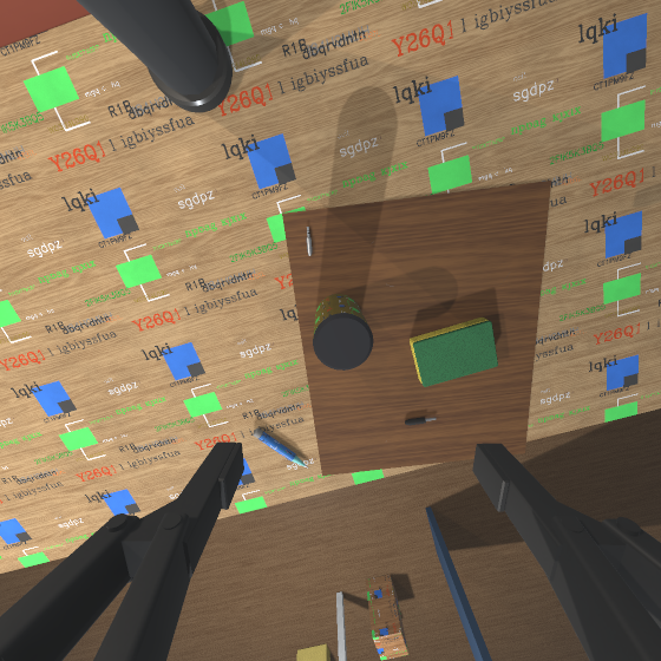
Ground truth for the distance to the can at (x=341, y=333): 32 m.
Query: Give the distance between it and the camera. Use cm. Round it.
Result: 32 m can't be right. It looks like about 32 cm.
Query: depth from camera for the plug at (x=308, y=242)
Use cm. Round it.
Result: 40 cm.
